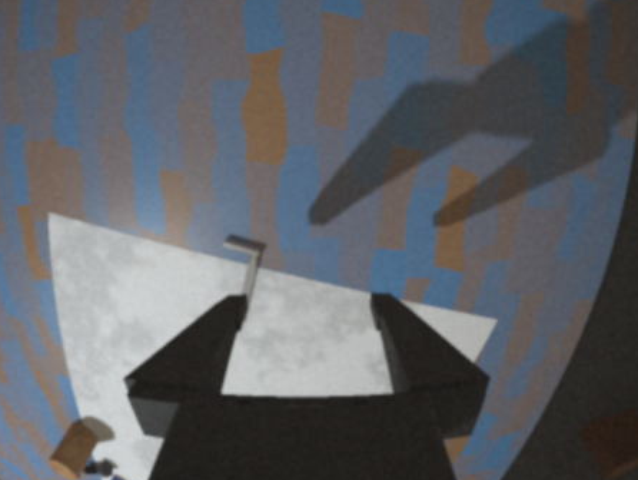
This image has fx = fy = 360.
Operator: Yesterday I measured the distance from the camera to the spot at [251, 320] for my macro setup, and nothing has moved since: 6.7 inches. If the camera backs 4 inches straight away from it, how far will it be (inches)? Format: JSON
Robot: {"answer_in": 10.7}
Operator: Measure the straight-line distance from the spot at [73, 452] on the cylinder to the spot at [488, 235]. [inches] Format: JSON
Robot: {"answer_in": 11.9}
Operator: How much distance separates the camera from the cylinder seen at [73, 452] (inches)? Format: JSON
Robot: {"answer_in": 7.4}
